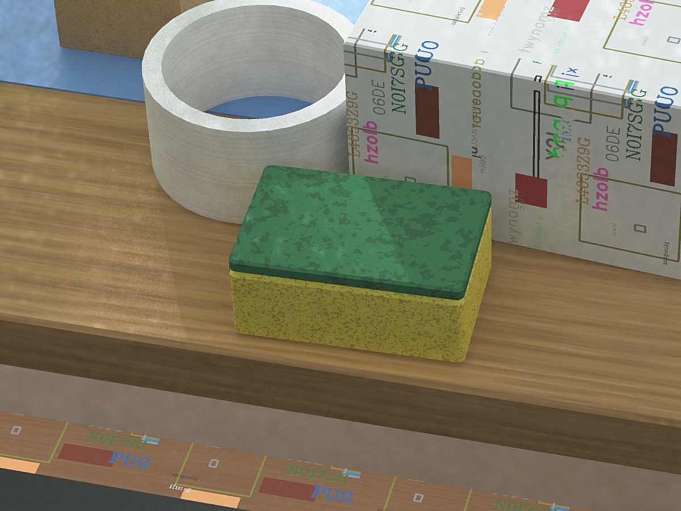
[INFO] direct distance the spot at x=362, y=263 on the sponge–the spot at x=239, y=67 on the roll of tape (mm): 160
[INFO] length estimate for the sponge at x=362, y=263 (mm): 101
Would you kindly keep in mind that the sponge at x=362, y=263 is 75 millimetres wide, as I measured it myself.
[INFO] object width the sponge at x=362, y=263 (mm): 75
